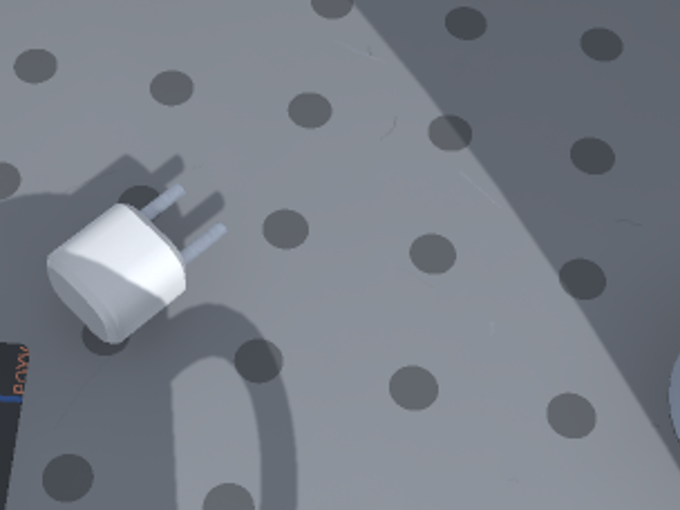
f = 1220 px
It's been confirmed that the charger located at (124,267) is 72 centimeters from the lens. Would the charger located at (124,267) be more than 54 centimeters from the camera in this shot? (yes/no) Yes
